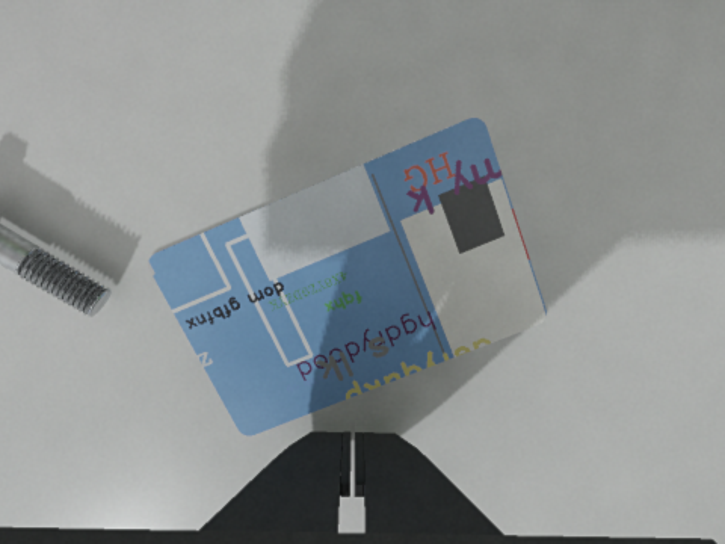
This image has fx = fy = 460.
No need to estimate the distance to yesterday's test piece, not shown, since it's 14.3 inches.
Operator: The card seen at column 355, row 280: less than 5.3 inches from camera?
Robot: yes
